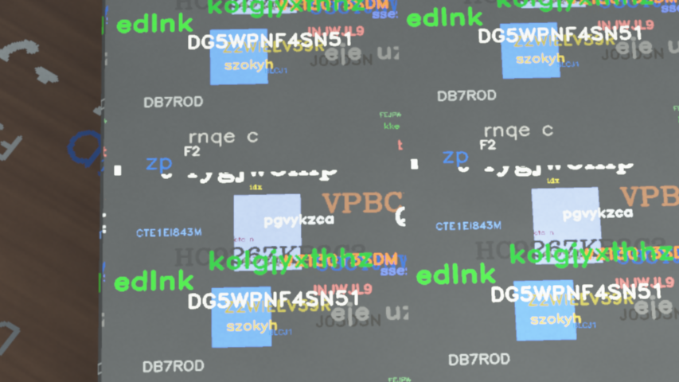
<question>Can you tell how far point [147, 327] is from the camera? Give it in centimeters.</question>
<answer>The depth is 76.4cm.</answer>
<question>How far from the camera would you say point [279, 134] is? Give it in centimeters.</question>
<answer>Approximately 78.7cm.</answer>
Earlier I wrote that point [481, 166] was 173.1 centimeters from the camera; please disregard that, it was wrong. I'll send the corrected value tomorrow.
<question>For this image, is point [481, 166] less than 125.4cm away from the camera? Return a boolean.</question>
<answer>True</answer>
